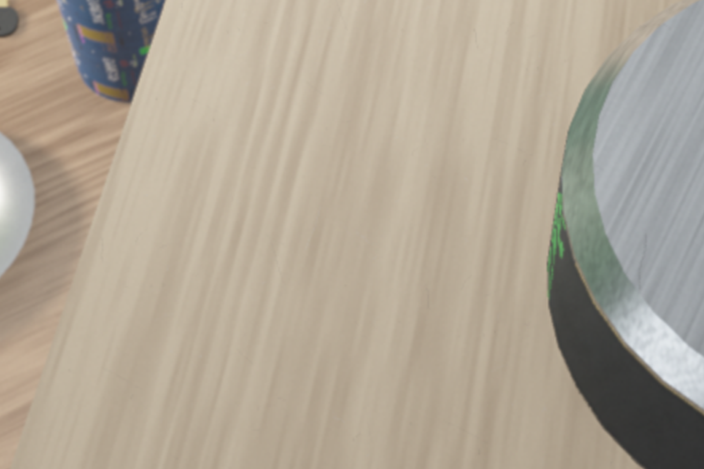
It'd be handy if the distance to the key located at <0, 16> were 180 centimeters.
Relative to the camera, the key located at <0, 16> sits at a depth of 92.6 centimeters.
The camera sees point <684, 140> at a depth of 21.1 centimeters.
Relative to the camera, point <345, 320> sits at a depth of 23.8 centimeters.
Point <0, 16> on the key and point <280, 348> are 73.6 centimeters apart.
